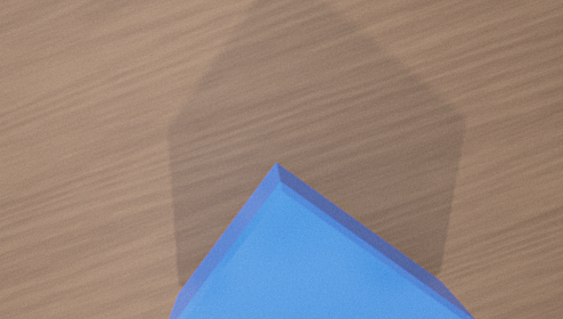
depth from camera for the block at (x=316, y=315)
0.107 m

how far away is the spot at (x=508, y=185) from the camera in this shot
0.132 m

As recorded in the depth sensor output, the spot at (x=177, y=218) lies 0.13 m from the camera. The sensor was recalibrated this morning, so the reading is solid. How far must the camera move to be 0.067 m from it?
0.063 m

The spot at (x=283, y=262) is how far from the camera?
0.105 m

